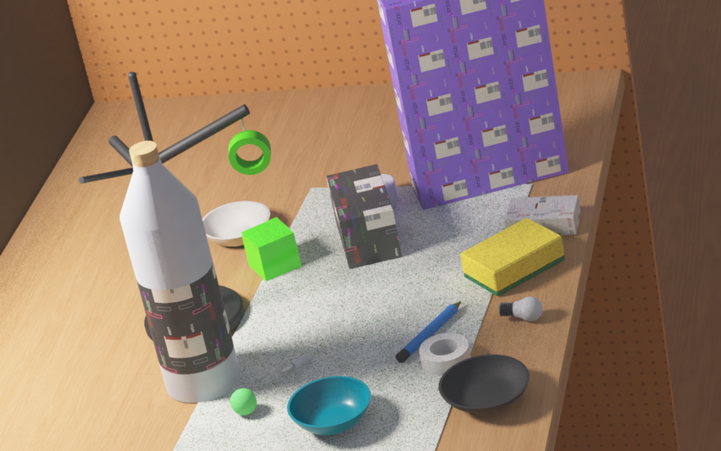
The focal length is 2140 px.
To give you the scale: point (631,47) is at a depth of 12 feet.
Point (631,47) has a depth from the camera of 12 feet.
